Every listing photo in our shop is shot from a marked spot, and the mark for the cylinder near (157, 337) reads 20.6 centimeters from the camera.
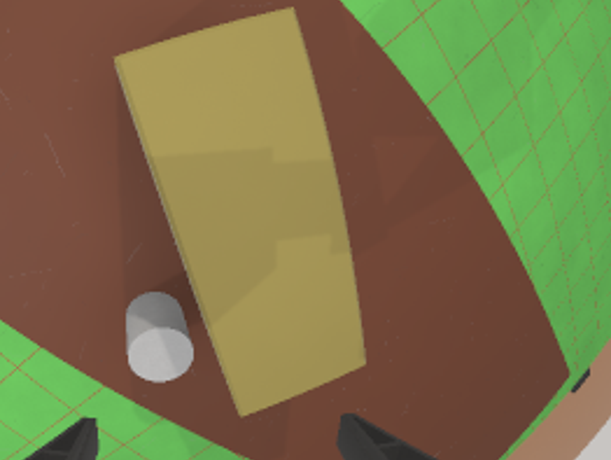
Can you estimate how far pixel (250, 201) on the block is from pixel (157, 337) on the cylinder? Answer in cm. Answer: about 10.1 centimeters
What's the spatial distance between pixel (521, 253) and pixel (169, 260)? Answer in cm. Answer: about 30.9 centimeters
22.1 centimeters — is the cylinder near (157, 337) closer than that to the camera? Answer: yes
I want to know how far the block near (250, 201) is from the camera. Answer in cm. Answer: about 15.2 centimeters
